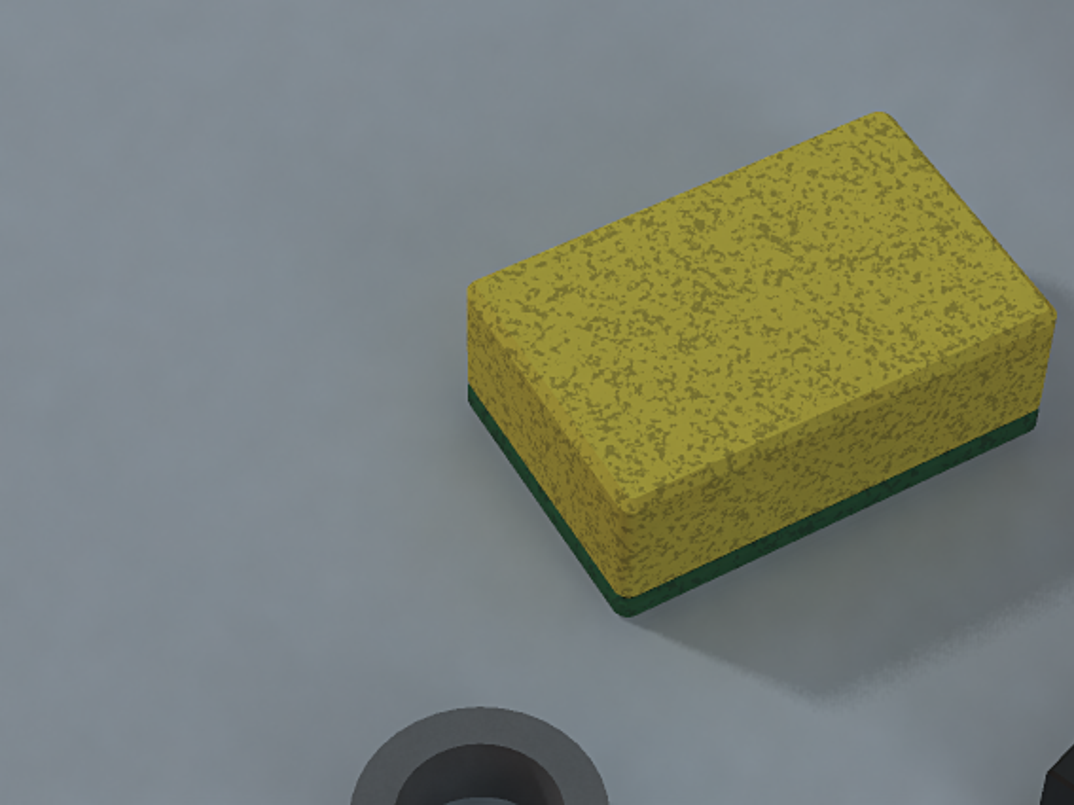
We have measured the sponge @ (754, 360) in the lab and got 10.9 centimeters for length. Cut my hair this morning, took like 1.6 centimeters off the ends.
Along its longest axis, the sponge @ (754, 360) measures 10.9 centimeters.
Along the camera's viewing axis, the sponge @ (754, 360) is 69.2 centimeters out.
